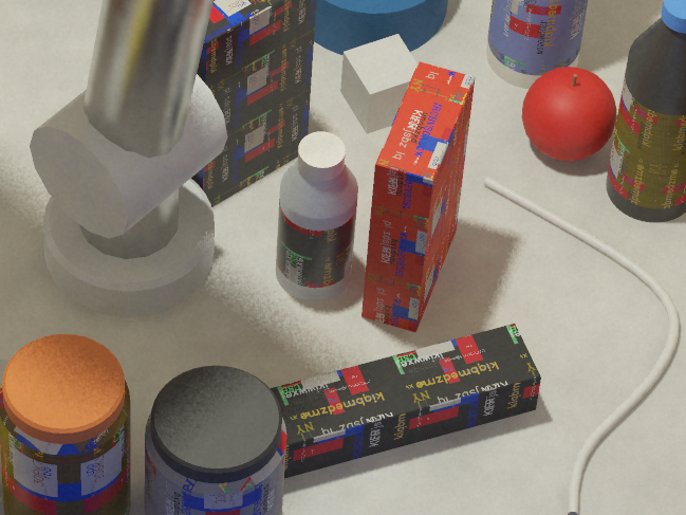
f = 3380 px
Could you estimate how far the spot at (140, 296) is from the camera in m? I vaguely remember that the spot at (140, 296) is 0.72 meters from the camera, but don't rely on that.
2.2 meters
